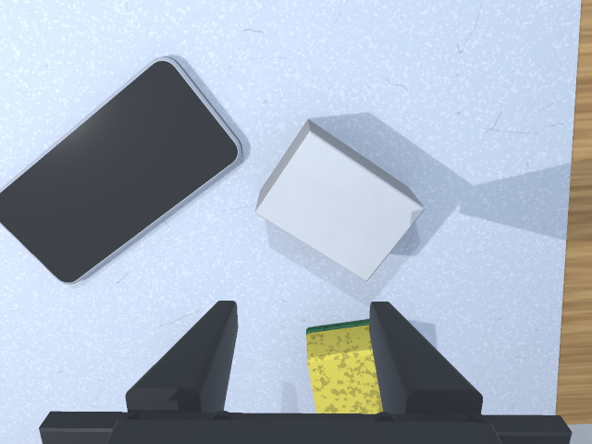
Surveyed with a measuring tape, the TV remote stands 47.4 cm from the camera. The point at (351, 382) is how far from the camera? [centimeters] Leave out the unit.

29.6

